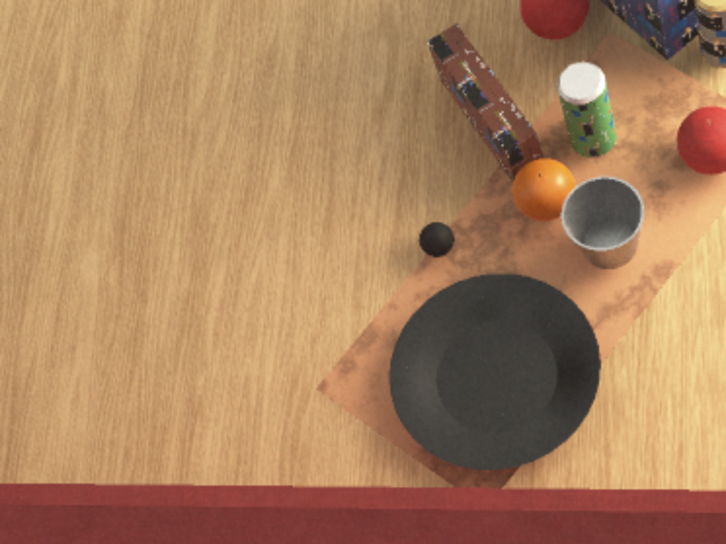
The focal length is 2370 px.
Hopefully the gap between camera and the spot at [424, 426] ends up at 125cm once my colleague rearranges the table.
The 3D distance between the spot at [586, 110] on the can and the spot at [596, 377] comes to 29cm.
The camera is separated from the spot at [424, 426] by 258cm.
